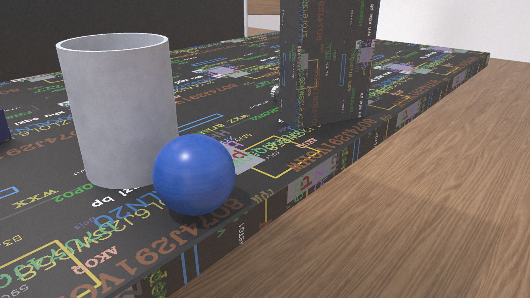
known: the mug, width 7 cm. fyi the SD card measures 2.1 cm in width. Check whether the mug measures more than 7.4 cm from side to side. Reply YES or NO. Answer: NO
